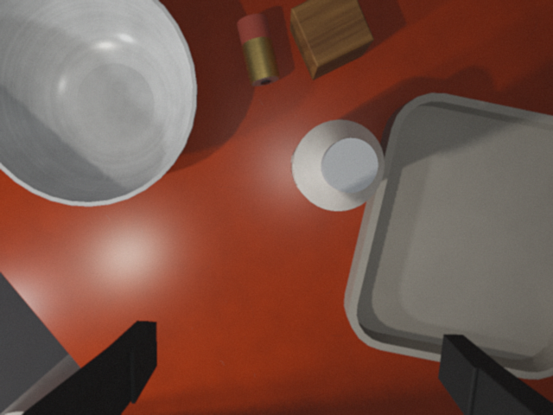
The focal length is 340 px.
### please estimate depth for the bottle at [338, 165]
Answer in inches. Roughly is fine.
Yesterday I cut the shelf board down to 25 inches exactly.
around 7 inches

